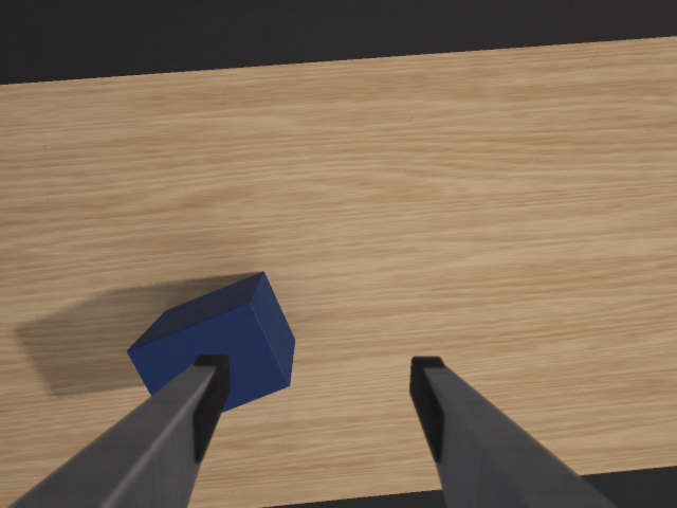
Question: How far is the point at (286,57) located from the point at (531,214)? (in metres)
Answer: 0.162 m

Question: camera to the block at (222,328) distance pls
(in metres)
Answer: 0.205 m

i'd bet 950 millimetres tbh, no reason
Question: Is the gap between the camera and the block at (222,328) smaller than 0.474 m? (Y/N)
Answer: Y

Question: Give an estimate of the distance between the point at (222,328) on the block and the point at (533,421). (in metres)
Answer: 0.21 m

